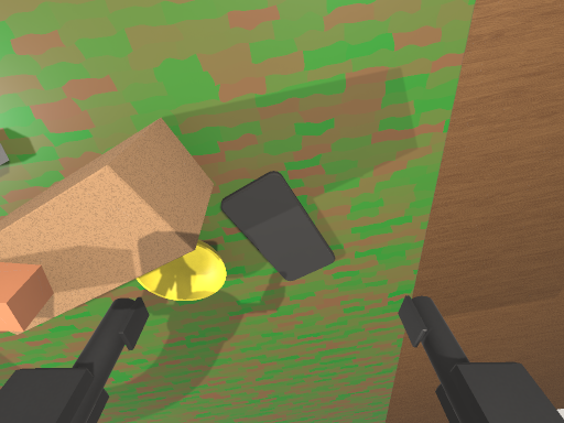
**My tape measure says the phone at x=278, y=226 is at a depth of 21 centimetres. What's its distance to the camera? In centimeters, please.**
21 centimetres

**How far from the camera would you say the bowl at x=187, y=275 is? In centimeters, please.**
24 centimetres

